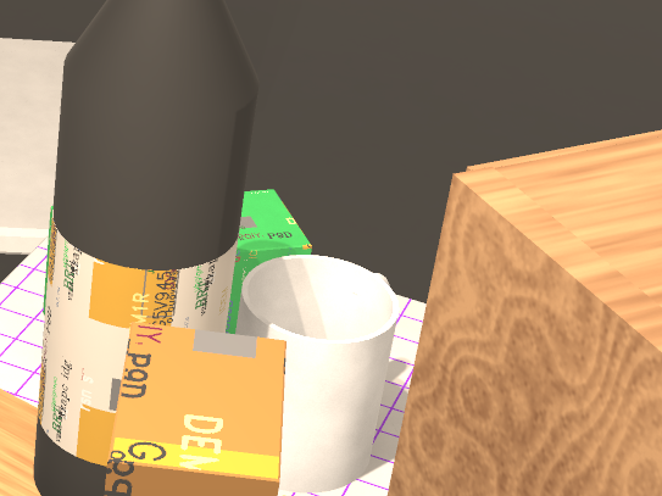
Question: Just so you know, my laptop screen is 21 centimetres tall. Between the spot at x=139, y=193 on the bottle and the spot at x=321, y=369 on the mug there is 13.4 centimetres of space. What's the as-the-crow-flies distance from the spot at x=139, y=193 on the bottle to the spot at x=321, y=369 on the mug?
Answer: 13.4 centimetres

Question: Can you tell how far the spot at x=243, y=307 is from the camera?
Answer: 80.6 centimetres

